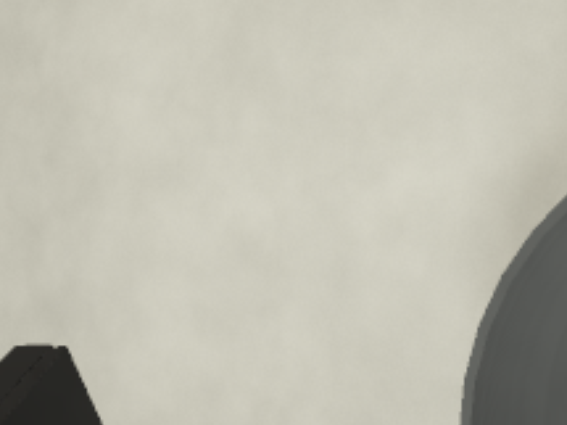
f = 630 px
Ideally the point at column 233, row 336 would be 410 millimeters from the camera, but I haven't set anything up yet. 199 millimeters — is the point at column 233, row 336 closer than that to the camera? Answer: nope
